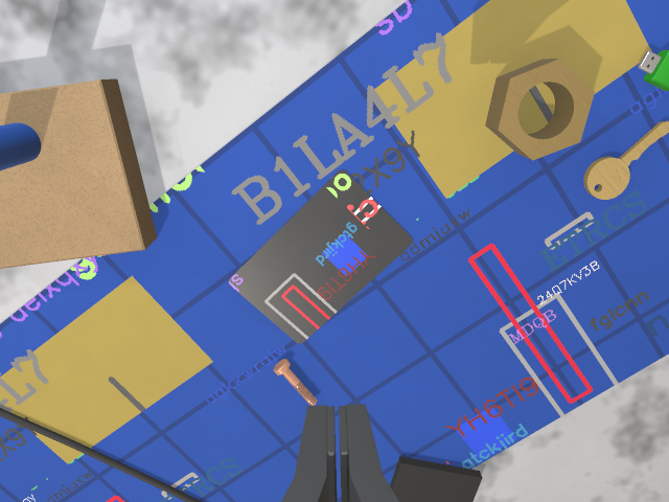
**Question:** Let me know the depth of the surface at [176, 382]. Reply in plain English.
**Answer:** About 0.301 m.

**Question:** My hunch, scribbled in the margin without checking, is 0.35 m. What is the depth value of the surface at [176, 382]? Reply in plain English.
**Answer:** Around 0.301 m.

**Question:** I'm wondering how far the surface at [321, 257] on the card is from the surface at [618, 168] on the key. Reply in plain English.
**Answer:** Estimated: 0.154 m.

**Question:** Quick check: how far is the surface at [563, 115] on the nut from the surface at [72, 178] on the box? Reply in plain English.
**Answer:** Around 0.227 m.

